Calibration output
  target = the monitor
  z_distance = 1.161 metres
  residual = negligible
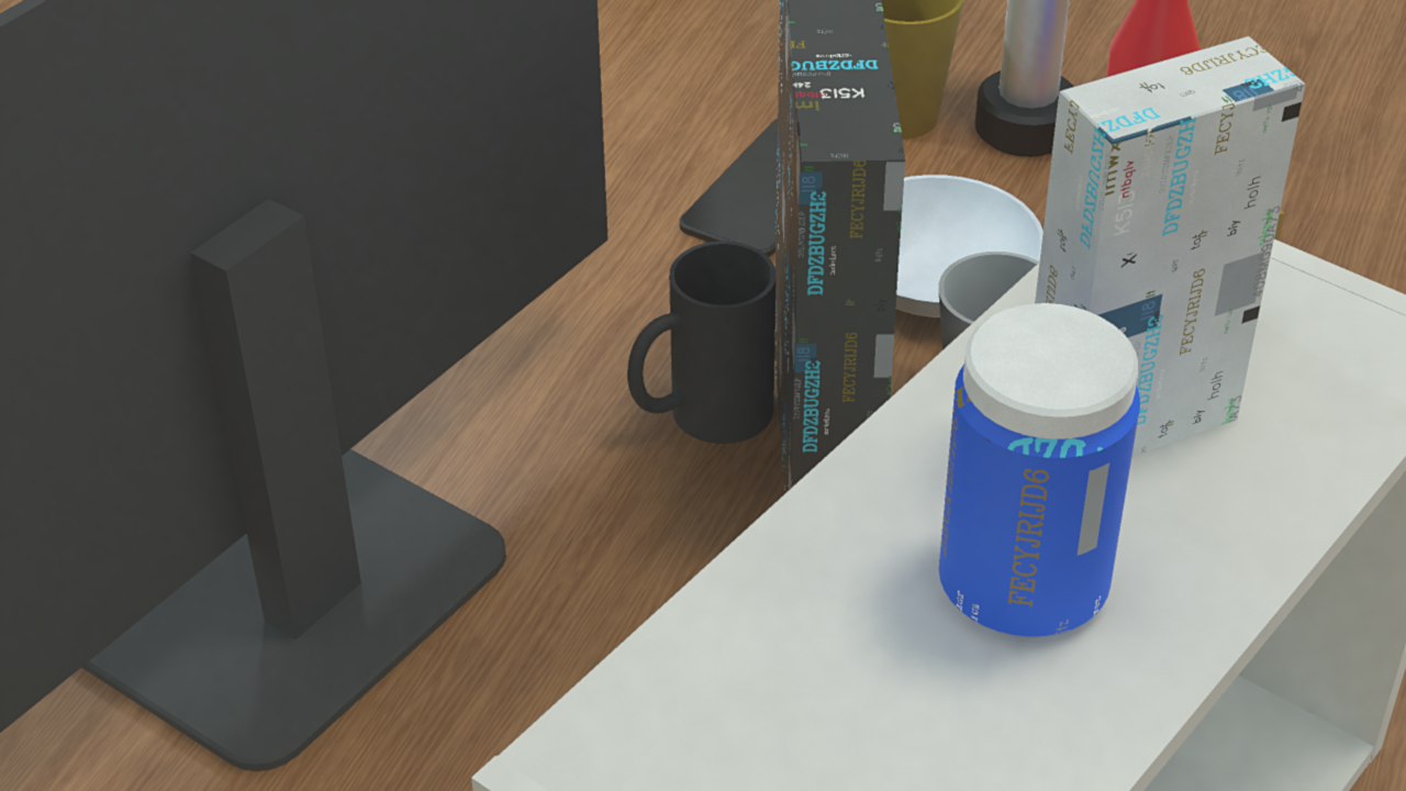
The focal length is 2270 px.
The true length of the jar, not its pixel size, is 0.134 metres.
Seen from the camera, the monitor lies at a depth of 1.161 metres.
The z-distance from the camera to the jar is 0.846 metres.
